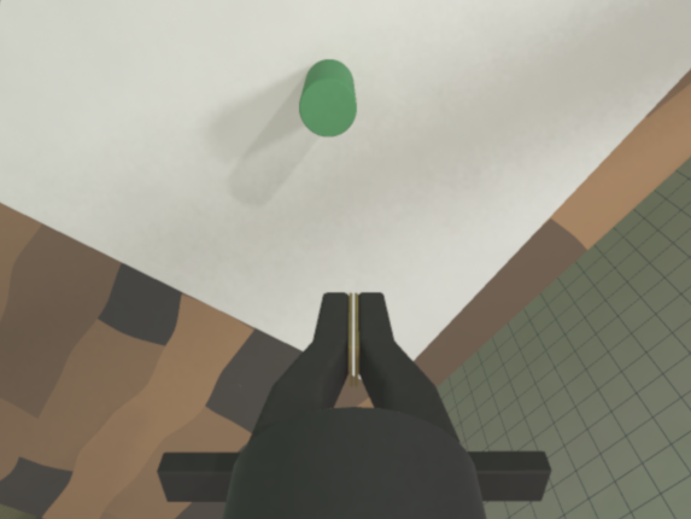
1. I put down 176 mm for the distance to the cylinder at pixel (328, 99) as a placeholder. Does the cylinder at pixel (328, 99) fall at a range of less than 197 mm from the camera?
no
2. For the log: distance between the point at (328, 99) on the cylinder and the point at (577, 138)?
About 162 mm apart.
